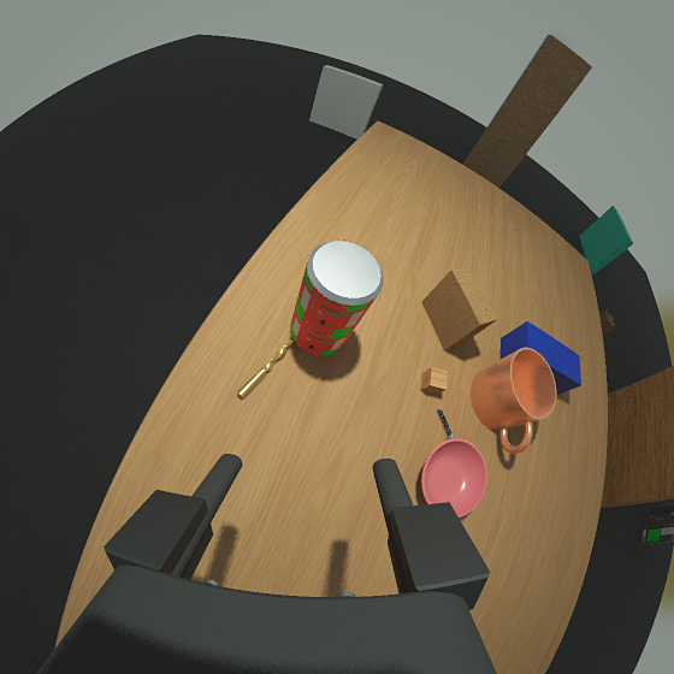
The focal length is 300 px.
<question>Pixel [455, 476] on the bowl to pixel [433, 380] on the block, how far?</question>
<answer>11.9 centimetres</answer>
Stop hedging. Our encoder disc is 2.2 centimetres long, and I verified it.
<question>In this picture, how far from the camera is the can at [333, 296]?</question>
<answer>23.1 centimetres</answer>
